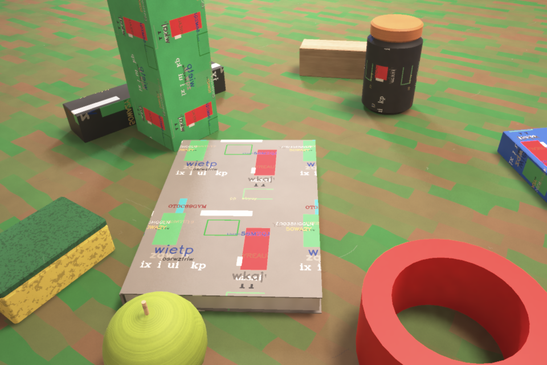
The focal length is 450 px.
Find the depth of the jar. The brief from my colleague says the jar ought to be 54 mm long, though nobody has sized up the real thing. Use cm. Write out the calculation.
Actual size ~ 11.5 cm
Endpoints: (386, 115), (397, 14)
Size in pixels = sqrt((397 - 386)**2 + (115 - 14)**2) = 102 px
Distance from the camera = focal length * actual size / size in pixels = 450 * 11.5 / 102 = 50.7 cm
